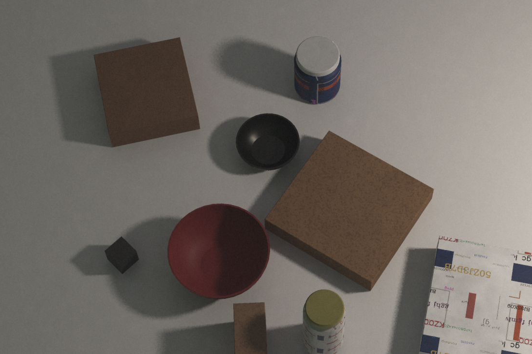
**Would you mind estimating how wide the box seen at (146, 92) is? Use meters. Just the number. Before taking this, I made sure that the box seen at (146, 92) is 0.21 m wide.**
0.21

